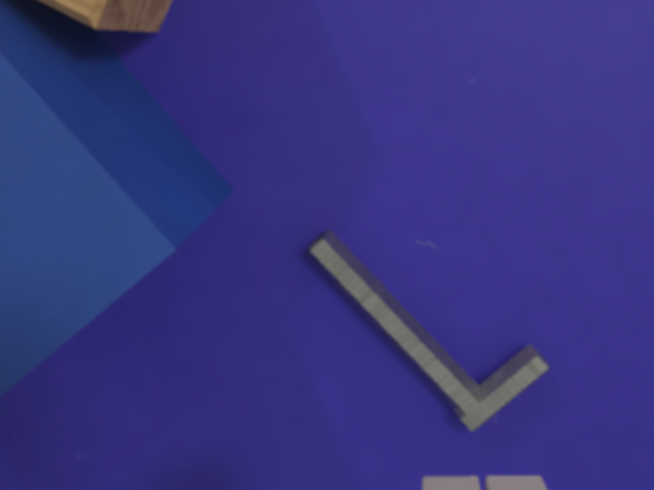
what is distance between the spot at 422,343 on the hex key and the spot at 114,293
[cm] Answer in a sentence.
The segment joining the spot at 422,343 on the hex key and the spot at 114,293 has a length of 8.2 centimetres.
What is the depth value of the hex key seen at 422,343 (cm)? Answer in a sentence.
The hex key seen at 422,343 is at a depth of 20.3 centimetres.
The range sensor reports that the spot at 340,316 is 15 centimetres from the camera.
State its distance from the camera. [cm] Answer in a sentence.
The spot at 340,316 has a depth from the camera of 15 centimetres.
